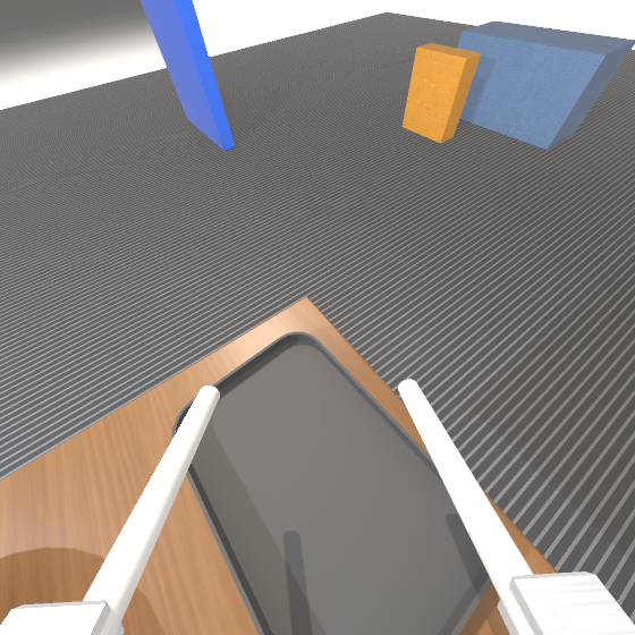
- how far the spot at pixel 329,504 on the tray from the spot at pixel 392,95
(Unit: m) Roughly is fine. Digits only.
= 2.88
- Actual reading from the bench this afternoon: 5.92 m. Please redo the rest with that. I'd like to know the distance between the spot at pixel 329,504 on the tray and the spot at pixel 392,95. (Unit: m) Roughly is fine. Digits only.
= 5.92
